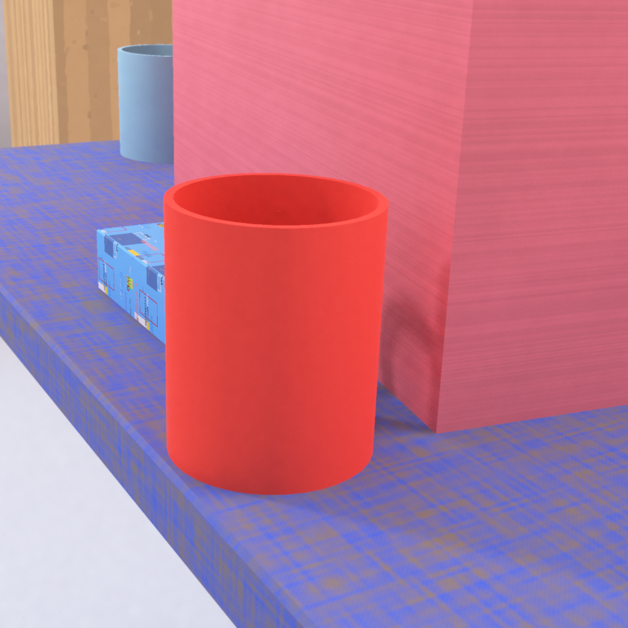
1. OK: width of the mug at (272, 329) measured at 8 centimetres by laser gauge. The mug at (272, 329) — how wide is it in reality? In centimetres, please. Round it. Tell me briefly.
From what you told me, 8 centimetres.
